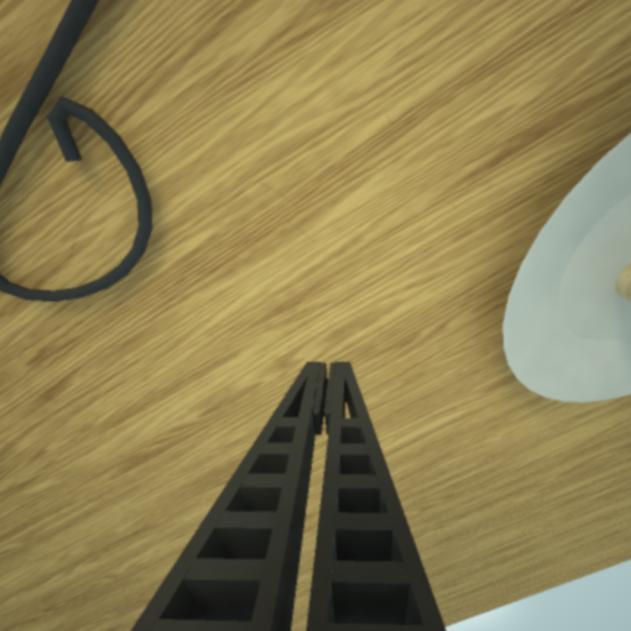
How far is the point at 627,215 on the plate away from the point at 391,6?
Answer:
Roughly 6.5in.
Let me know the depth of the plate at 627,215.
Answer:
Roughly 6.9in.
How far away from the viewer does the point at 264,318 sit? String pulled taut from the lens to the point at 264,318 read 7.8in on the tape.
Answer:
7.8in.
